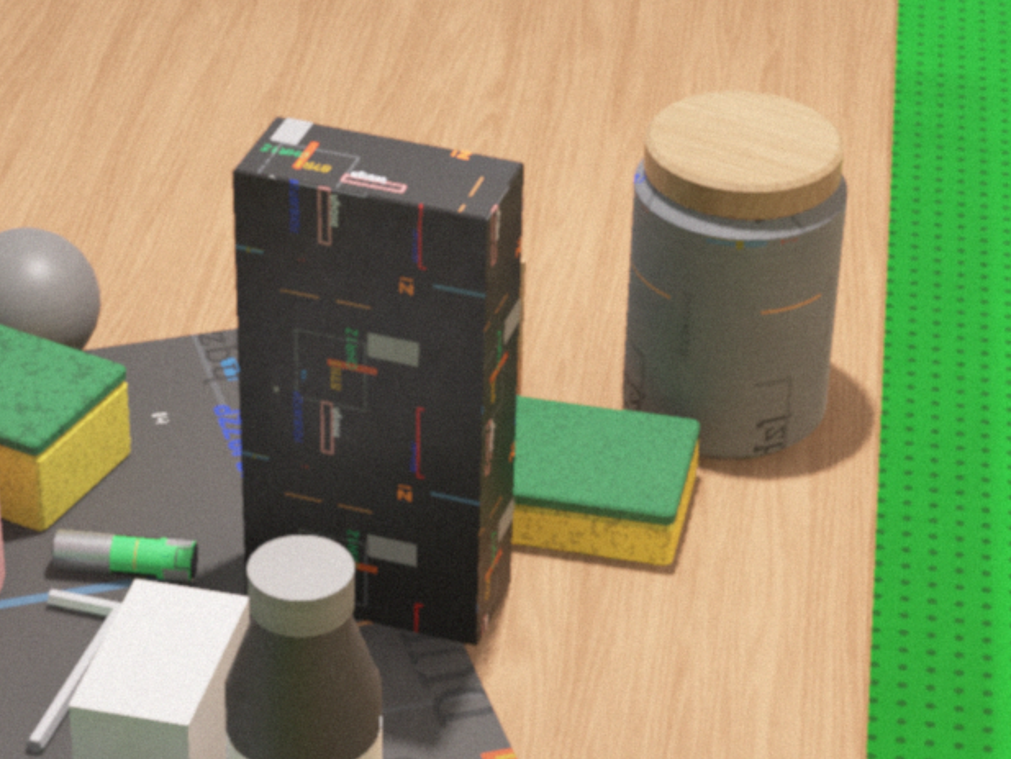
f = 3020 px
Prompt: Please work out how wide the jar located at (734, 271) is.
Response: About 7.7 cm.

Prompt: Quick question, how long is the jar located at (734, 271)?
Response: About 13.8 cm.

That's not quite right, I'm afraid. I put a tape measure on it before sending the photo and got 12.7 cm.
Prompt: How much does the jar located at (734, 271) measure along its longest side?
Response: 12.7 cm.

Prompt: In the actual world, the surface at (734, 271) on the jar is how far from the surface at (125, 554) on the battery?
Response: About 22.2 cm.

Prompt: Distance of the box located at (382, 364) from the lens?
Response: About 91.7 cm.

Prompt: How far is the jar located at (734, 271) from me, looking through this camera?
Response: About 100.8 cm.

